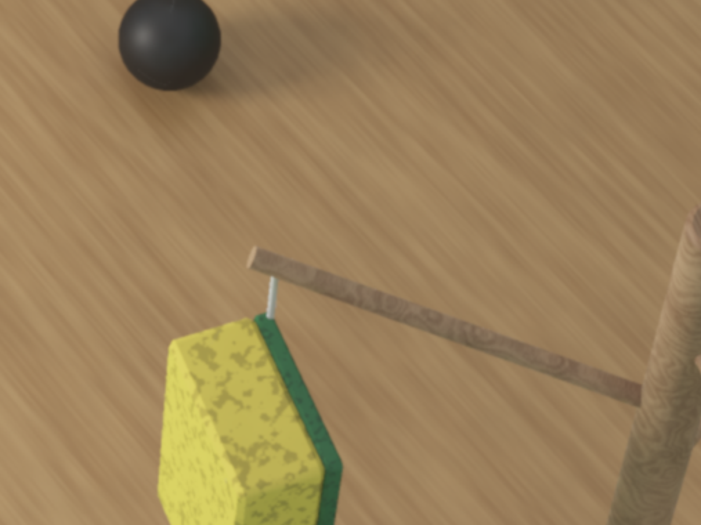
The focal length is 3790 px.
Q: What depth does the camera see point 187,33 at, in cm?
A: About 153.9 cm.
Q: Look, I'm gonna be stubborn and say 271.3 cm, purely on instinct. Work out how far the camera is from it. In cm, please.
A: About 153.9 cm.
